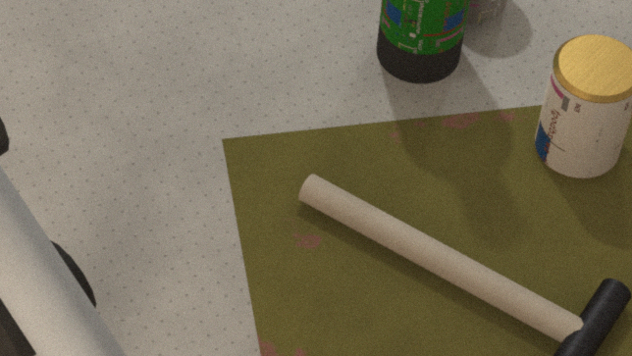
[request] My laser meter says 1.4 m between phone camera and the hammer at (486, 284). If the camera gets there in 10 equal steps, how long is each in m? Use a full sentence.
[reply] Going by the figure you gave, it's 0.14 m.
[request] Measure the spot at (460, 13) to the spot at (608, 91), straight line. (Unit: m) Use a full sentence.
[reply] The distance from the spot at (460, 13) to the spot at (608, 91) is 0.16 m.
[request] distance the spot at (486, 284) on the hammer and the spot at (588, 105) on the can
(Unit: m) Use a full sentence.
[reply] The direct distance between the spot at (486, 284) on the hammer and the spot at (588, 105) on the can works out to 0.17 m.
